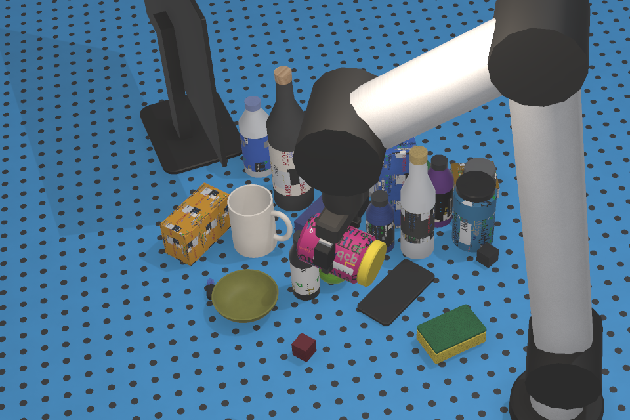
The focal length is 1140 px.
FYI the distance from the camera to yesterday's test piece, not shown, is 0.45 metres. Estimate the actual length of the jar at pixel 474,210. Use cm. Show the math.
Depth ≈ 200.5 cm
Edge pixels: (472, 251), (476, 171)
Span in pixels = sqrt((476 - 472)^2 + (251 - 171)^2) = 80 px
Physical span = depth * span in pixels / focal length = 200.5 * 80 / 1140 = 14.1 cm
